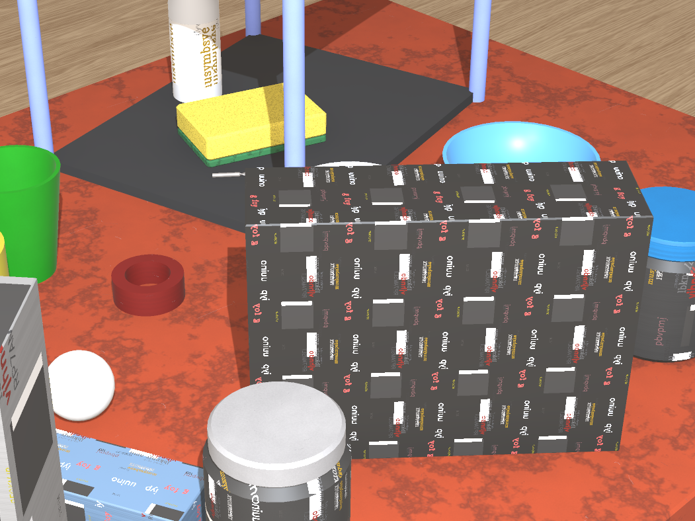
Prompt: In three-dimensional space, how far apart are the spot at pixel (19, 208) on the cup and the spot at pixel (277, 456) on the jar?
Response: ~14.2 in

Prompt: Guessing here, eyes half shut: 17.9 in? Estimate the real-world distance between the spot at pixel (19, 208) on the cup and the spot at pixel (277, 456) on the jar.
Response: ~14.2 in

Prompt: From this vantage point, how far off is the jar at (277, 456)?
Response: ~27.1 in

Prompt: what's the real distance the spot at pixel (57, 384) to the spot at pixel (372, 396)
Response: ~7.6 in

